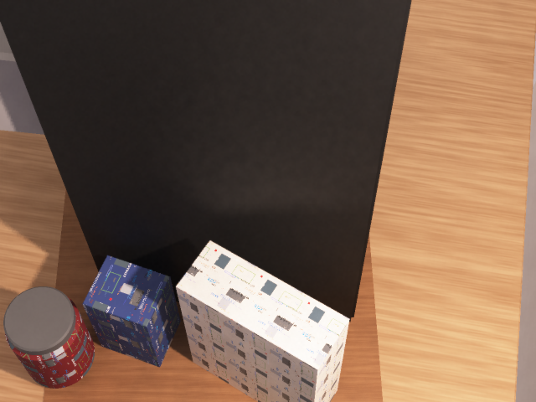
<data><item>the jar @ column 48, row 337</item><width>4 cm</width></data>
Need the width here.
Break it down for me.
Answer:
Actual size: about 4.0 cm (as stated)
No estimate is needed, so the answer is 4.0 cm.
